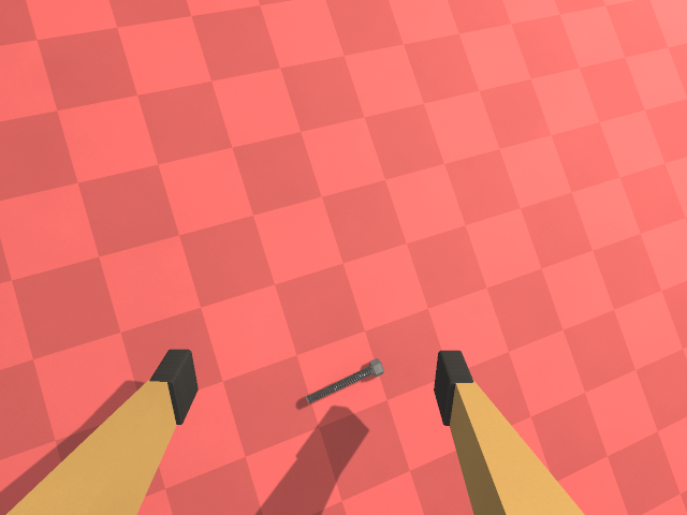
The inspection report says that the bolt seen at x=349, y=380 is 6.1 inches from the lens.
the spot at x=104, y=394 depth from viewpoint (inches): 5.6
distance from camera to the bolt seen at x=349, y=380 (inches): 6.1
